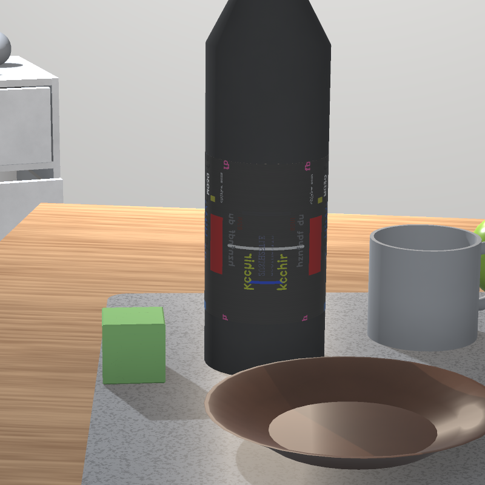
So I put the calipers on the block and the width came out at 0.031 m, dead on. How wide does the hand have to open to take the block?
0.031 m
